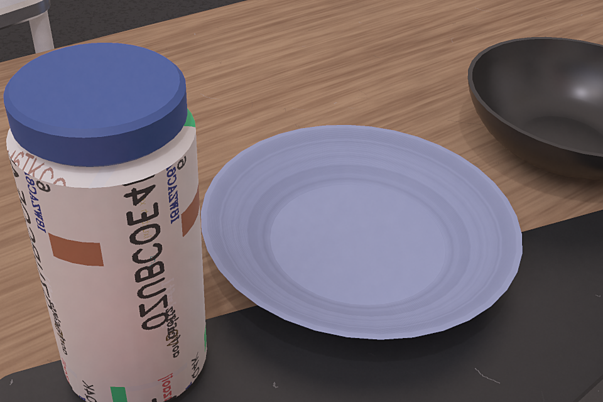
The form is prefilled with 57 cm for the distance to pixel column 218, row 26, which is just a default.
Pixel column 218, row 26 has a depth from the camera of 61.4 cm.
